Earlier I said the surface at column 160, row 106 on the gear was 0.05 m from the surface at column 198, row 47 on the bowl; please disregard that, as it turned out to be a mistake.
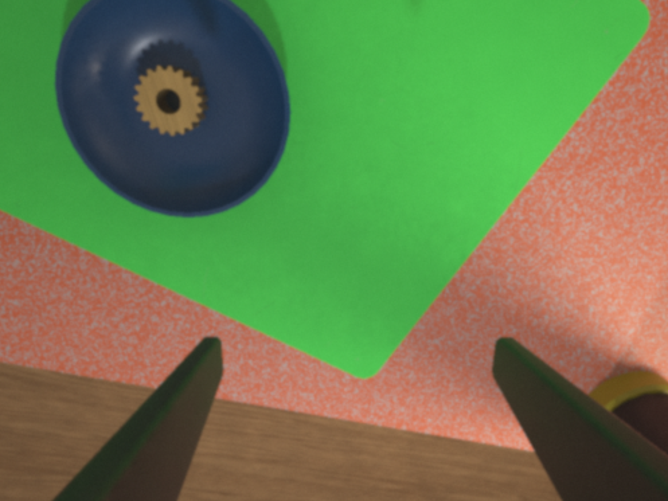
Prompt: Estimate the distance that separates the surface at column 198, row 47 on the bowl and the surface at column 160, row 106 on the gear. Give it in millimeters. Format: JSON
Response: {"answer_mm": 40}

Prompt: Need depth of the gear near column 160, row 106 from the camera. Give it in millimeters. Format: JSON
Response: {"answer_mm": 228}

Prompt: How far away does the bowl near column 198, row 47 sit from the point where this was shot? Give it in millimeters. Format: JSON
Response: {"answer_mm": 231}

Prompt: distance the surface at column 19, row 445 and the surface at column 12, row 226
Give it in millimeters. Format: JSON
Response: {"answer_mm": 1149}

